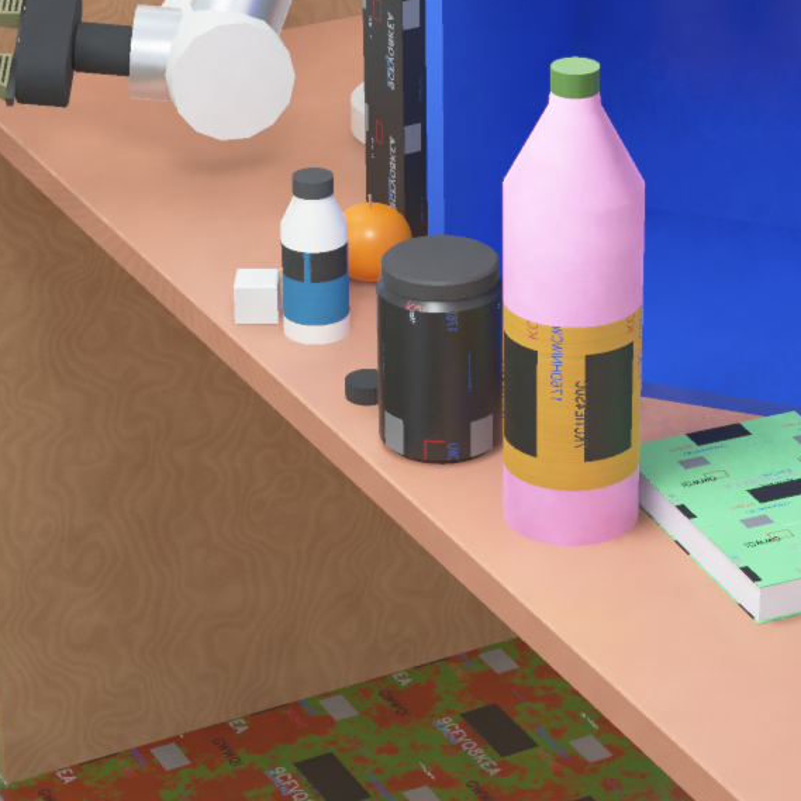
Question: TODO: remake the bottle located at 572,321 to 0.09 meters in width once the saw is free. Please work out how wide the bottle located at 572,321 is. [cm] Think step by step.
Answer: Distance ~ 190.1 cm
Opposite edges: (503, 300), (643, 303)
Apparent size = sqrt((643 - 503)**2 + (303 - 300)**2) = 140 px
Focal length ~ 3040 px
Actual size = distance * apparent size / focal length = 190.1 * 140 / 3040 = 8.8 cm
